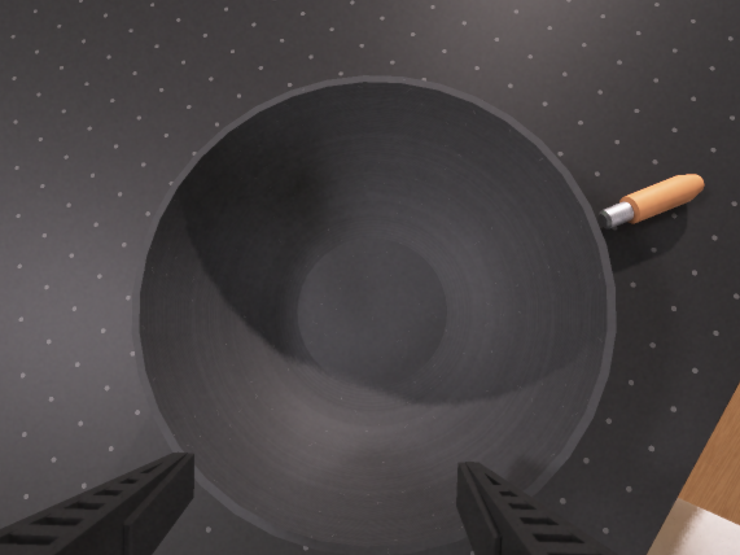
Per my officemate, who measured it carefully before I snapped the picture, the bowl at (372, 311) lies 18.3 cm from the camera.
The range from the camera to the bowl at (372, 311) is 18.3 cm.
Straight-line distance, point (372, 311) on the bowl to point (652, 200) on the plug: 12.4 cm.
